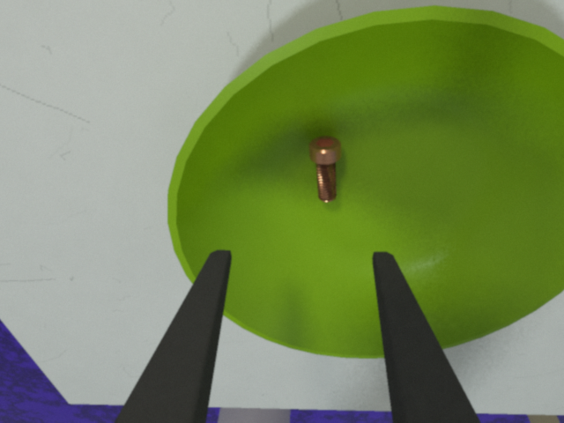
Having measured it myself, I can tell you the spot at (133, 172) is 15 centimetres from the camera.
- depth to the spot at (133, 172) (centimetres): 15
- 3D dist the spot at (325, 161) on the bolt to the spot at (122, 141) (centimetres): 7.6
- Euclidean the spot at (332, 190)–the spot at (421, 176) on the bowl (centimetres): 3.6
